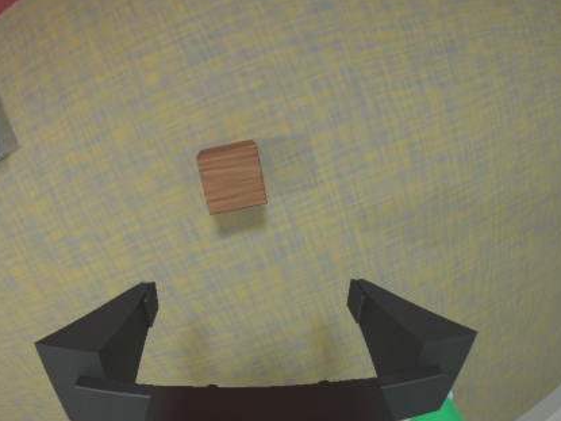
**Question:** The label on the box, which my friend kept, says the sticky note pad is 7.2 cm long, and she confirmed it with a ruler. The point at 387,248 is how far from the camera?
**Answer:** 32.8 cm from the camera.

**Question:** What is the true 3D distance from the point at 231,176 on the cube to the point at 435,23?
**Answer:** I'd say 25.3 cm.

